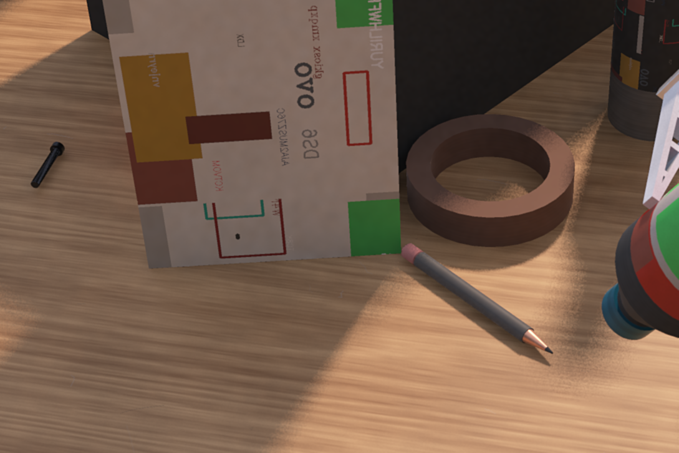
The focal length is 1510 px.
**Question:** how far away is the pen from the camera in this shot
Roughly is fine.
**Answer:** 89 cm

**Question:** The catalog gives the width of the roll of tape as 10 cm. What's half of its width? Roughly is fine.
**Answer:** 5 cm

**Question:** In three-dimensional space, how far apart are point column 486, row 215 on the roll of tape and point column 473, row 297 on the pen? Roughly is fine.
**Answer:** 6 cm

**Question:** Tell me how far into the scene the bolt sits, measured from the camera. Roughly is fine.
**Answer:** 98 cm

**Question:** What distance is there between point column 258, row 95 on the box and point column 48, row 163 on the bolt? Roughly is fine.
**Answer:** 21 cm

